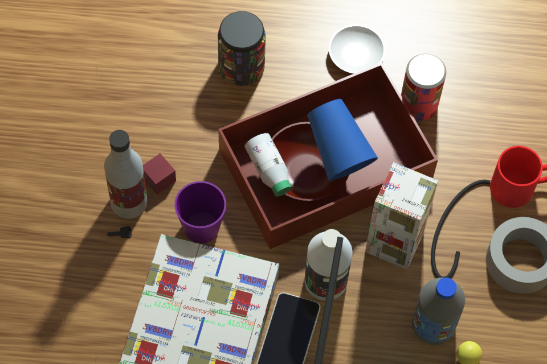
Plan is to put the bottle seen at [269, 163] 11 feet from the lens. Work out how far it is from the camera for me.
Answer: It's about 8 feet away.
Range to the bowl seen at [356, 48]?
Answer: About 8.7 feet.
